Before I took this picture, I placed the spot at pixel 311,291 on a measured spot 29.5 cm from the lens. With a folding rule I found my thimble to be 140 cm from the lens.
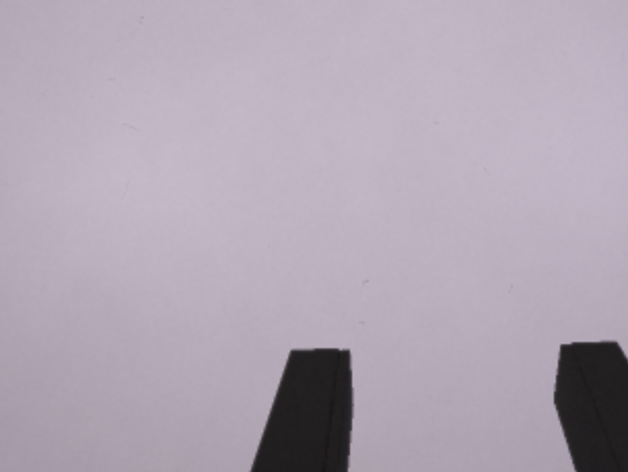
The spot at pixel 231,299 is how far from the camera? About 30.5 cm.
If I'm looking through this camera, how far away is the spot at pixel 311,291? 29.5 cm.
